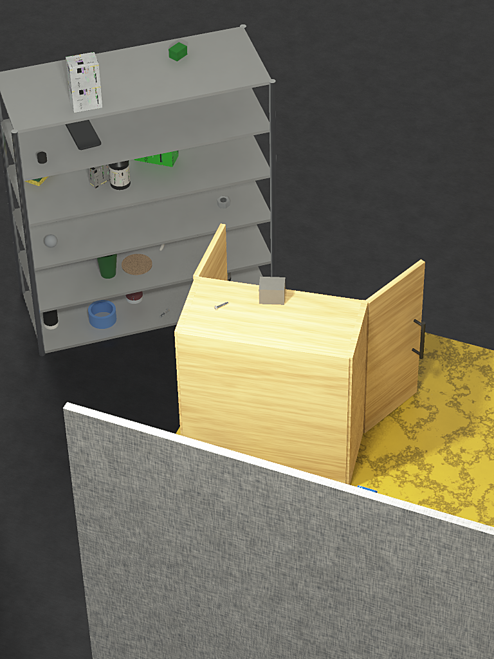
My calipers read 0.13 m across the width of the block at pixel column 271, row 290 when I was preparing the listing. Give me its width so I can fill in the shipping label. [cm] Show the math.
Physical span = 13.0 cm (as stated)
There's nothing to calculate: the width is 13.0 cm.
